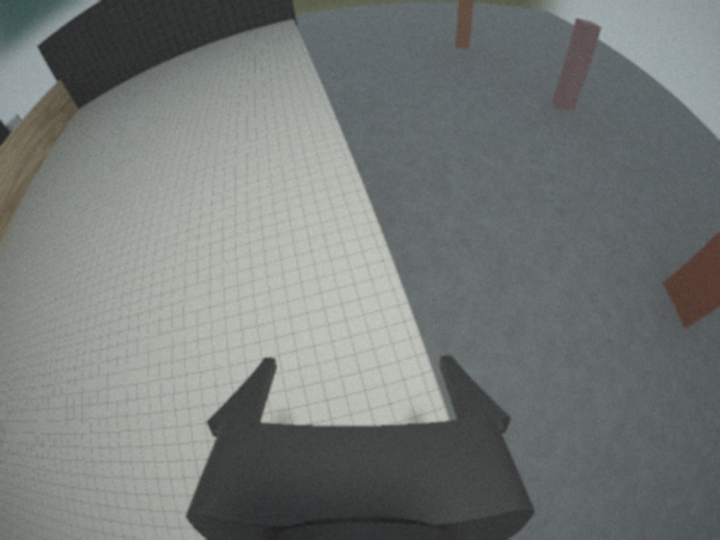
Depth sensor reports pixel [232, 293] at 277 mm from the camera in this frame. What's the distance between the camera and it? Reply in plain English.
The stated value is 277 mm.
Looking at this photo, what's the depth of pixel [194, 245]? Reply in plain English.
The depth is 310 mm.
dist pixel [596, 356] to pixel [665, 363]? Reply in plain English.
It comes to 353 mm.
